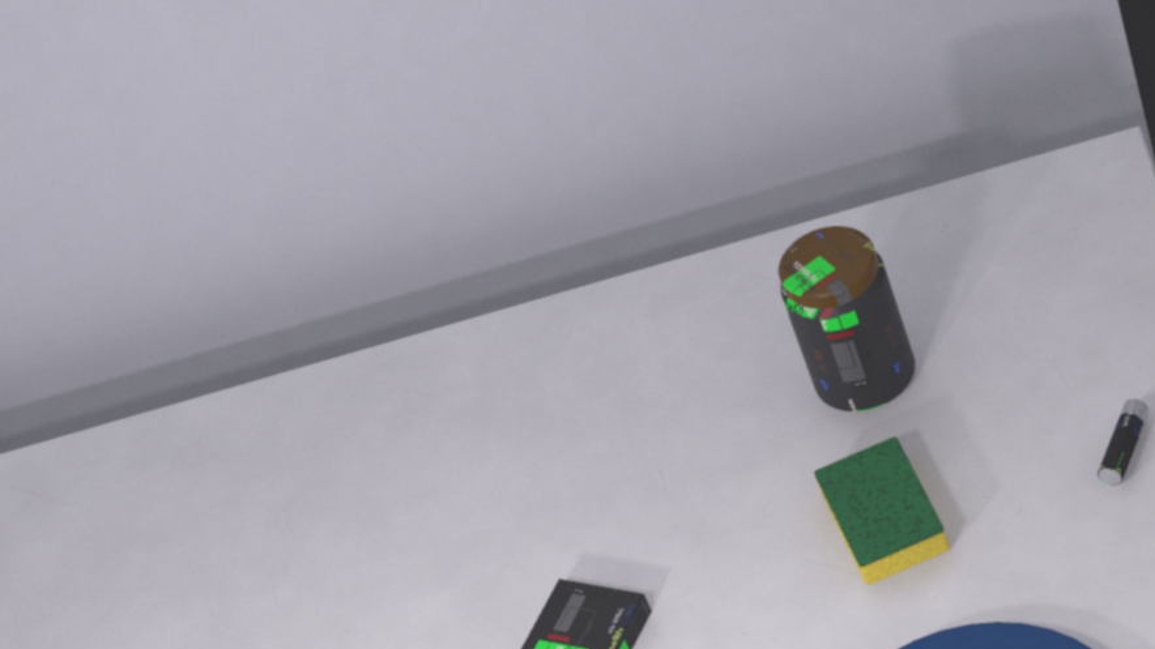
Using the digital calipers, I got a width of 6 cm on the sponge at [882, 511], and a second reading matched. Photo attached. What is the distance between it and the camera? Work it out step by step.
Actual size = 6.0 cm, as given
Edges: (839, 530), (924, 490)
Size in pixels = sqrt((924 - 839)^2 + (530 - 490)^2) = 94 px
Focal length: about 3450 px
Depth = focal length * actual size / size in pixels = 3450 * 6.0 / 94 = 220.2 cm
